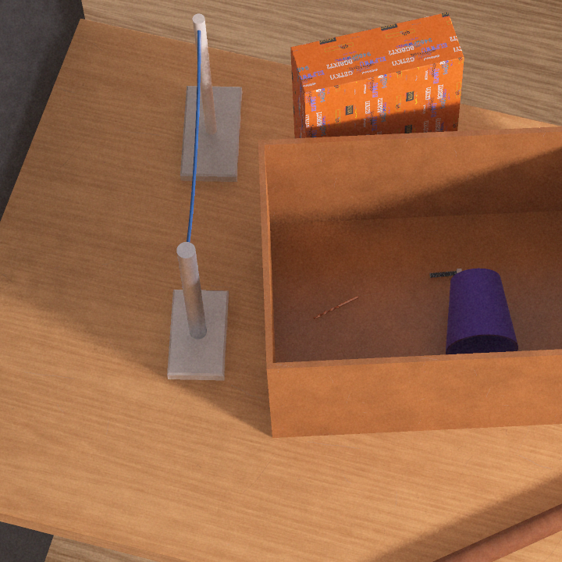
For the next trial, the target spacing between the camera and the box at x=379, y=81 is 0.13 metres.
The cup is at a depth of 2.11 metres.
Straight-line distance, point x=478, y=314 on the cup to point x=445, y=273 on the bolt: 0.11 metres.
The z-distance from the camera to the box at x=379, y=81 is 2.08 metres.
